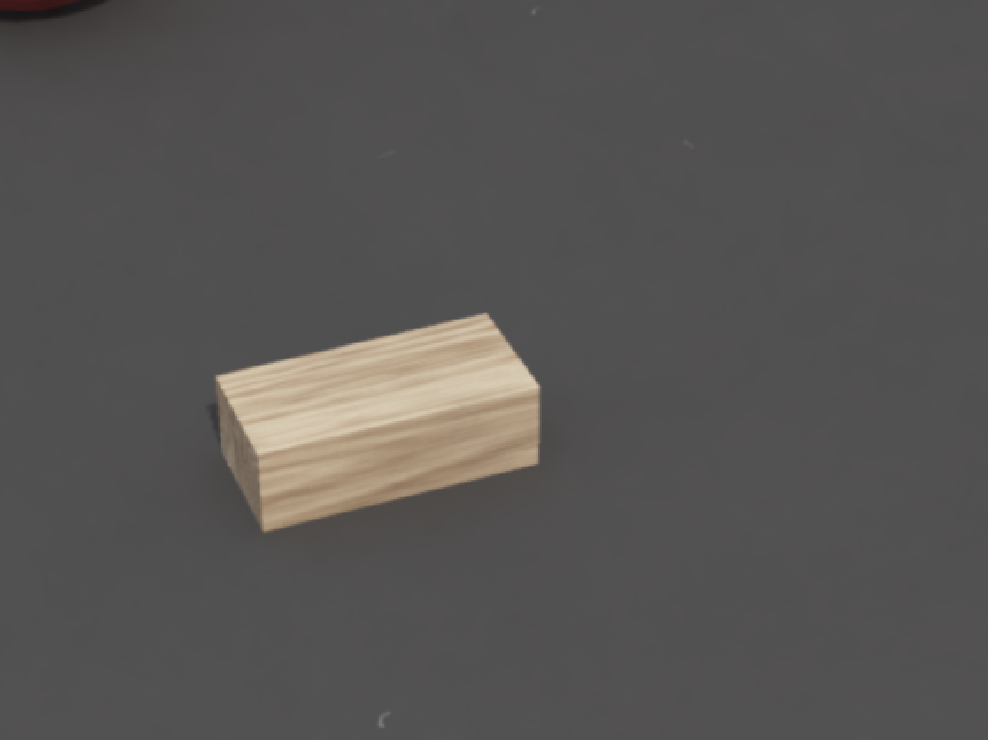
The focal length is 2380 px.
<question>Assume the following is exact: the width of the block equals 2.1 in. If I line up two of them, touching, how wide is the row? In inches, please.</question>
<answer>4.2 in</answer>
